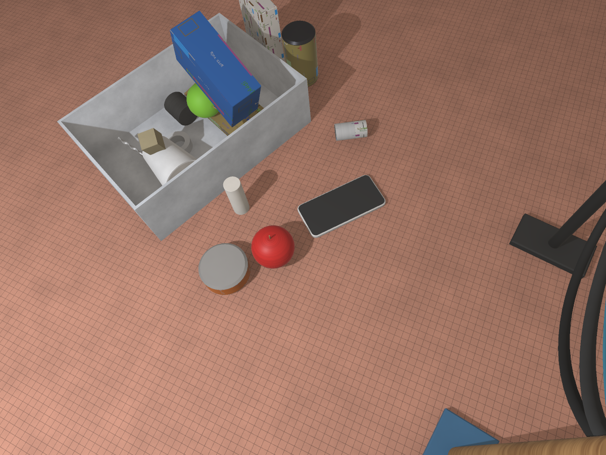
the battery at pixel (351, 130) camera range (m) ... 0.89
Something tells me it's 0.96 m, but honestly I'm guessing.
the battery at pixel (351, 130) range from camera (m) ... 0.89
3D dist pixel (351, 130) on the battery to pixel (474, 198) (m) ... 0.26
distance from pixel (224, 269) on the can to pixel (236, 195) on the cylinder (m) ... 0.13
